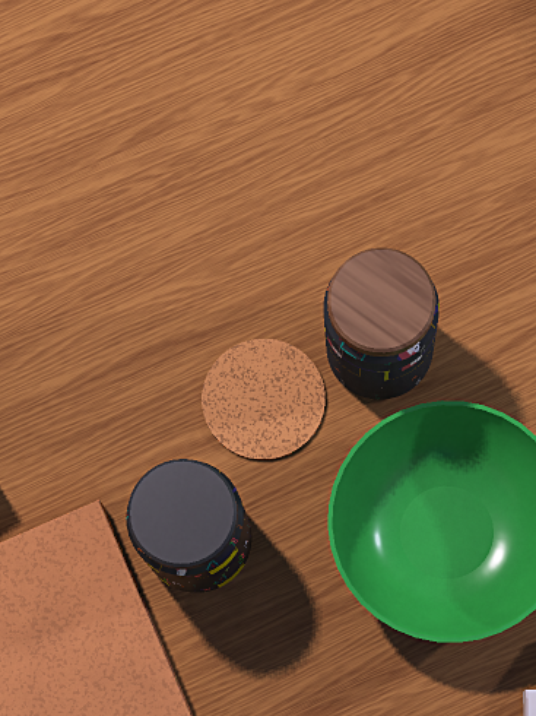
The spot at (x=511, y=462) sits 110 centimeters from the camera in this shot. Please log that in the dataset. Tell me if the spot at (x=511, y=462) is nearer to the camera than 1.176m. yep
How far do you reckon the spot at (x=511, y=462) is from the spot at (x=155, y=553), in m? 0.228
